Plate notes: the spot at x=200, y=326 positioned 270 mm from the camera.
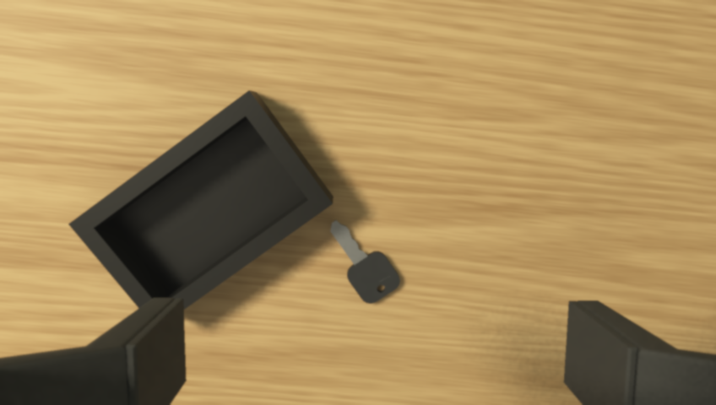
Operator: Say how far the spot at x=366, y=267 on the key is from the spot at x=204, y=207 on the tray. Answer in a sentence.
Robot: It comes to 83 mm.
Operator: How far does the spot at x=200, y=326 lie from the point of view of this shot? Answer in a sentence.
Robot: The camera is 270 mm from the spot at x=200, y=326.
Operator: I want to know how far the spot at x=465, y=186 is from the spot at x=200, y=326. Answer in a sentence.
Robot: I get 148 mm.
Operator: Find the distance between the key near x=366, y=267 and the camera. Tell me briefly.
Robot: Depth: 264 mm.
